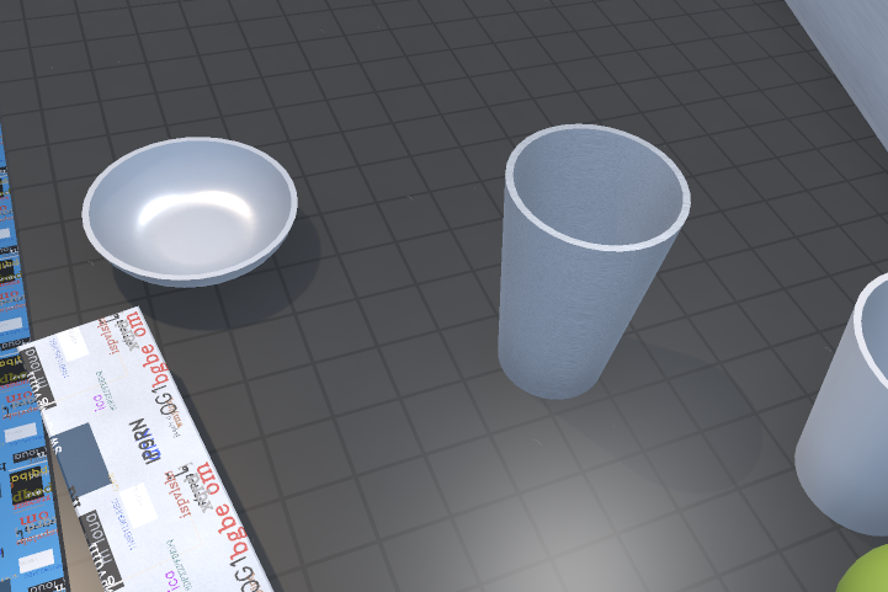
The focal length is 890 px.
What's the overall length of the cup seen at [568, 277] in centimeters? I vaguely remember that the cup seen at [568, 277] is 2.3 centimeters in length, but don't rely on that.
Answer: 12.1
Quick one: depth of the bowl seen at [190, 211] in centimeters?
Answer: 46.2
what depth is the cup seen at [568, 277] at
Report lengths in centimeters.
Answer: 34.1
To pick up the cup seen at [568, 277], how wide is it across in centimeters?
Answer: 6.3
